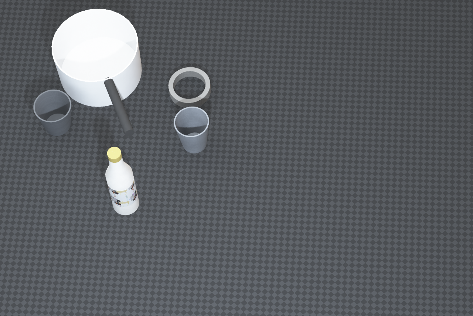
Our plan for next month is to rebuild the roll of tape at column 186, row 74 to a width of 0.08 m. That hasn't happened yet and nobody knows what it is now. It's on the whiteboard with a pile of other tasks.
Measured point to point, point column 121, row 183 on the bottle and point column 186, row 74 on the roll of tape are 0.4 m apart.
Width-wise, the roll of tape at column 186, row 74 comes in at 0.1 m.
